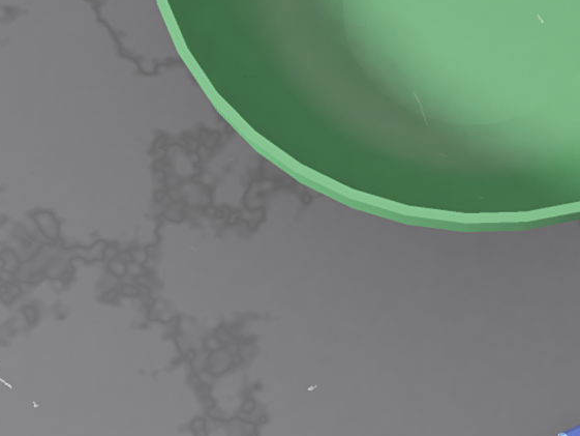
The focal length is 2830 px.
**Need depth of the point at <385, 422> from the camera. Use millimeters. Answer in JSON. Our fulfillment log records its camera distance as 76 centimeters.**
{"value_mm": 760}

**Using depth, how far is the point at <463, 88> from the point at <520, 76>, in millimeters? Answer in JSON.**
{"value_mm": 17}

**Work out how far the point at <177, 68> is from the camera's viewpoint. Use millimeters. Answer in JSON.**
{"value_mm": 805}

